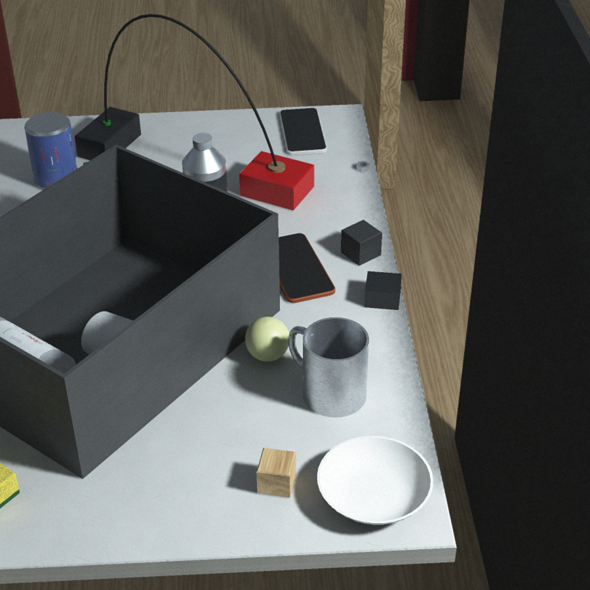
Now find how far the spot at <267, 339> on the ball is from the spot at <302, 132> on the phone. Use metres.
0.6 m
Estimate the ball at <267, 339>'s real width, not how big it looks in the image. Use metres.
0.06 m
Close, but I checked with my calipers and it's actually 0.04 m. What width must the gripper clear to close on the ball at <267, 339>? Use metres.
0.04 m
